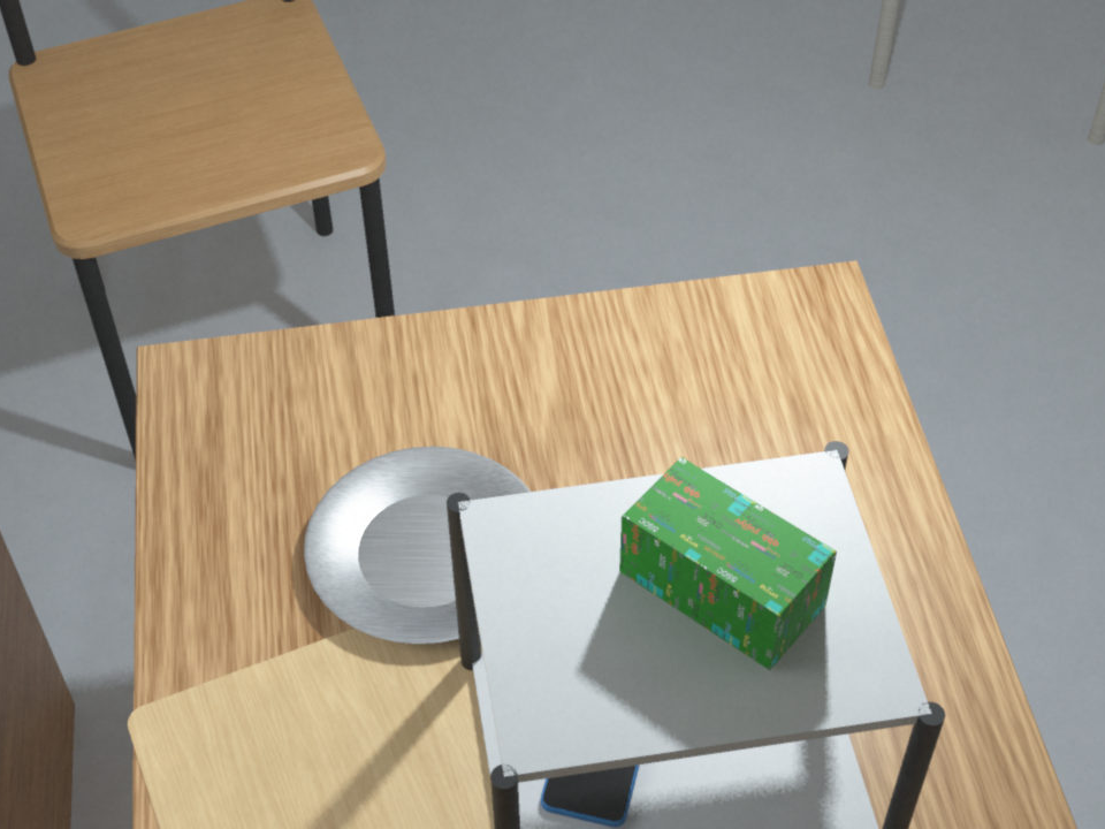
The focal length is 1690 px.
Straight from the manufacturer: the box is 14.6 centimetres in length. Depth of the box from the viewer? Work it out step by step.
Real size = 14.6 cm (given)
Edge pixels: (637, 501), (814, 618)
Size in pixels = sqrt((814 - 637)**2 + (618 - 501)**2) = 212 px
Distance from the camera = focal length * real size / size in pixels = 1690 * 14.6 / 212 = 116.4 cm
